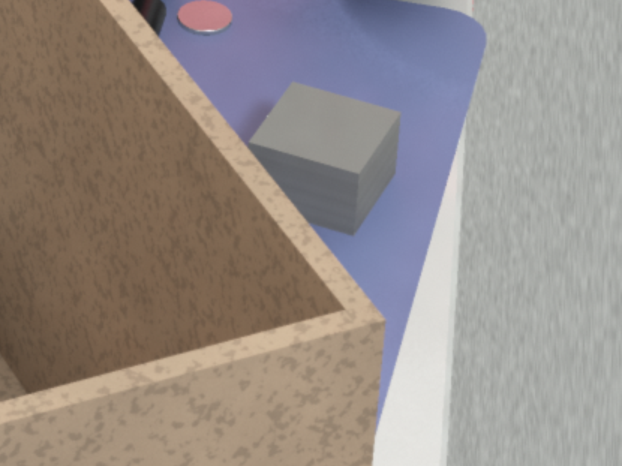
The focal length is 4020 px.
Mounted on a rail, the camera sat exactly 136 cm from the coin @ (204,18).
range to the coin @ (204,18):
136 cm.
